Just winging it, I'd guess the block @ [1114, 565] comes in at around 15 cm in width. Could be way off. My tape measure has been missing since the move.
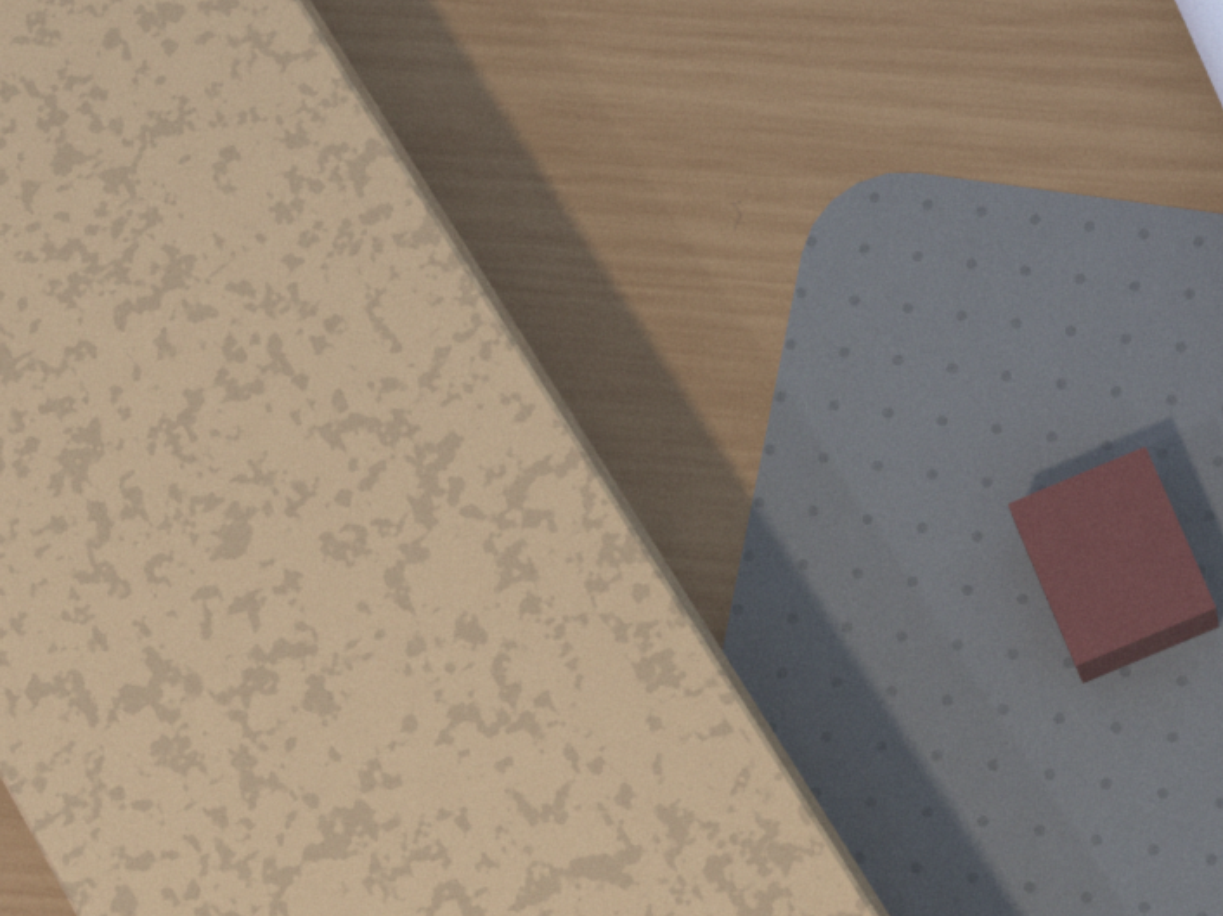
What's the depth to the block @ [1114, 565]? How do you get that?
Physical size ~ 2.4 cm
Edges: (1044, 594), (1183, 535)
Apparent size = sqrt((1183 - 1044)**2 + (594 - 535)**2) = 151 px
Focal length ~ 3460 px
Distance = focal length * physical size / apparent size = 3460 * 2.4 / 151 = 55.0 cm
